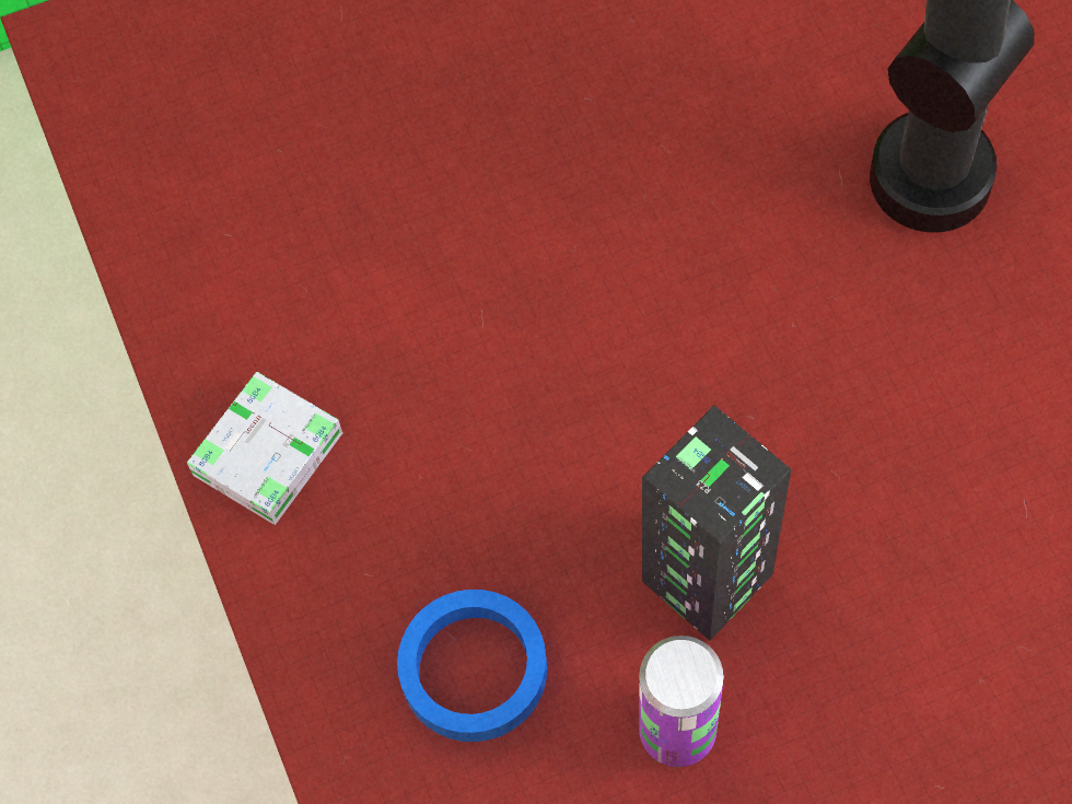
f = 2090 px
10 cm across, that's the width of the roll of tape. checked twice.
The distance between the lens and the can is 128 cm.
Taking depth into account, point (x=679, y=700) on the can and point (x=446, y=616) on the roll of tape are 21 cm apart.
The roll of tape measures 10 cm across.
